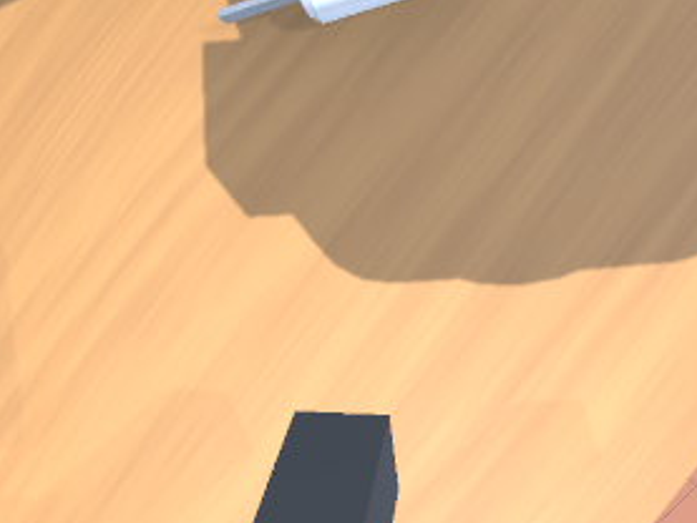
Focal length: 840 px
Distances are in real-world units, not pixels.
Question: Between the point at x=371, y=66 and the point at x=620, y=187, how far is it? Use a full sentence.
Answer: Between the point at x=620, y=187 and the point at x=371, y=66, the distance is 6 cm.

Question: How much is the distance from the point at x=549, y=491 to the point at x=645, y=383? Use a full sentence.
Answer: Between the point at x=549, y=491 and the point at x=645, y=383, the distance is 3.2 cm.

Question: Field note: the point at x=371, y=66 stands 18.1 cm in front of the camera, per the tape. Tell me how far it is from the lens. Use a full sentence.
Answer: The depth of the point at x=371, y=66 is 18.1 cm.

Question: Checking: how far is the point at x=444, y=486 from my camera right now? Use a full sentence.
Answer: The camera depth at the point at x=444, y=486 is 18.2 cm.

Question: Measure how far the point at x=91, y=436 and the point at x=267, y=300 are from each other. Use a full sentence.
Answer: As the crow flies, the point at x=91, y=436 to the point at x=267, y=300 is 5.5 cm.

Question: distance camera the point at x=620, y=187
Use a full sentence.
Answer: The camera is separated from the point at x=620, y=187 by 17.5 cm.

